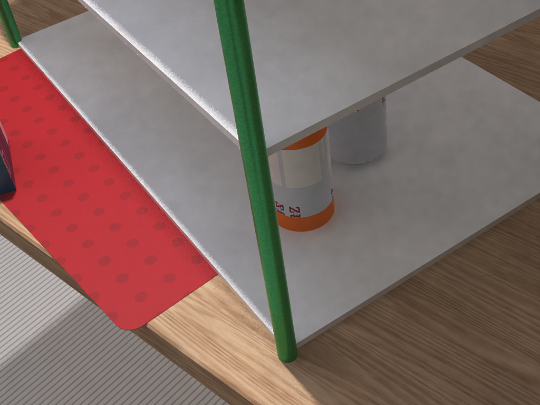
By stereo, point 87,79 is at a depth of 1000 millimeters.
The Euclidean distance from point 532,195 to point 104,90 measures 513 millimeters.
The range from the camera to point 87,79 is 1000 millimeters.
